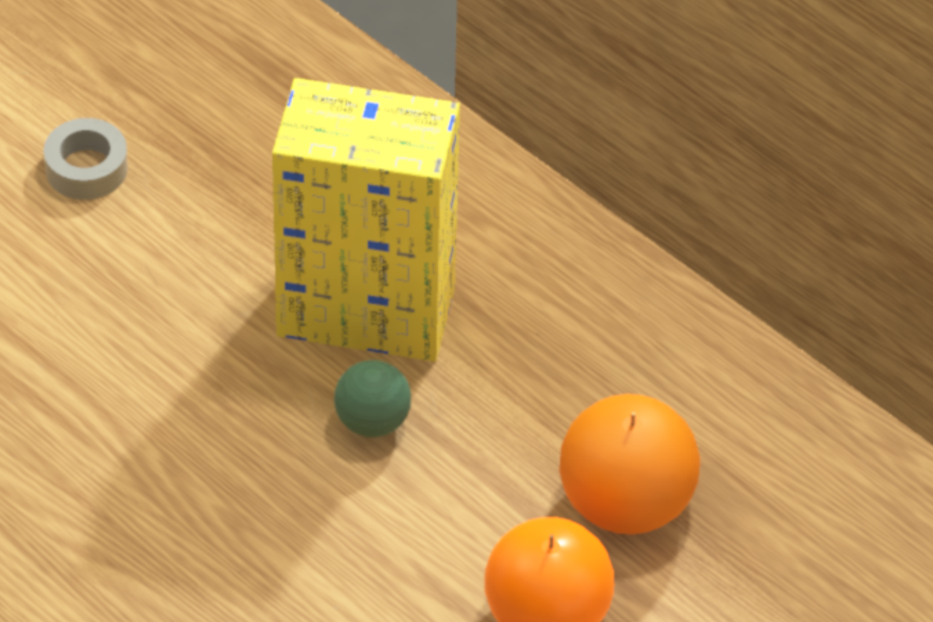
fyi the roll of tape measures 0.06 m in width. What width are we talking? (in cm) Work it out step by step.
Physical size ≈ 6.0 cm (as stated)
Answer: 6.0 cm
